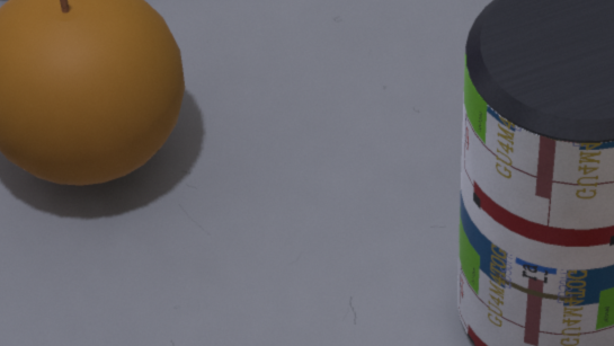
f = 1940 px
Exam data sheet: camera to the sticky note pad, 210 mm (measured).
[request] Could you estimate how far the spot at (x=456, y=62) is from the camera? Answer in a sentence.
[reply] I'd say 710 mm.
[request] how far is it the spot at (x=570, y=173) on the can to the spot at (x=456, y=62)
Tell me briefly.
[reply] Just about 182 mm.
